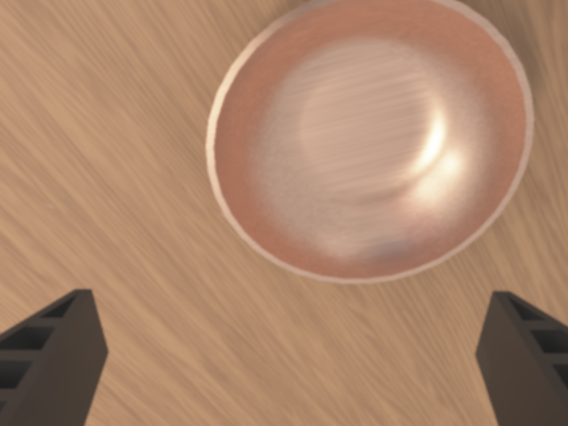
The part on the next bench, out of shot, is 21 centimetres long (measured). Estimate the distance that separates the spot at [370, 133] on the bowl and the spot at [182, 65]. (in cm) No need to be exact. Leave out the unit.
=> 9
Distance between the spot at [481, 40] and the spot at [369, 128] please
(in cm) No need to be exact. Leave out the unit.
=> 7
